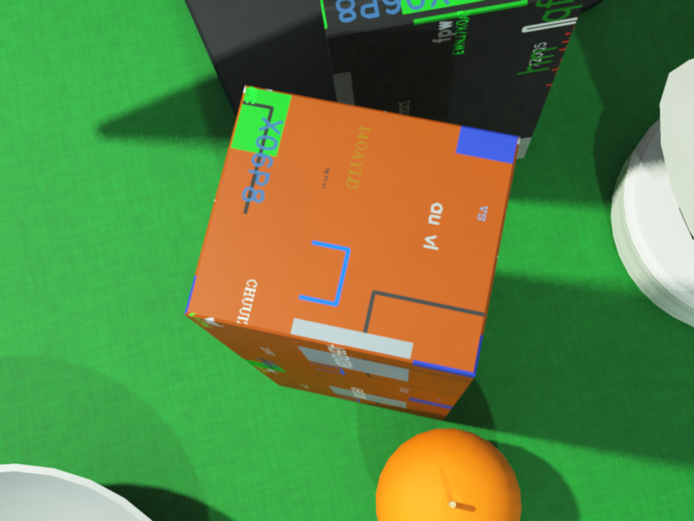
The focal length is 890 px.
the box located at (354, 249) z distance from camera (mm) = 248
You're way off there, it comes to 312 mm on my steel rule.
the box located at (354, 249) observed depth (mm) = 312
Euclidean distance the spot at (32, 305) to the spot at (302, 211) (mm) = 319
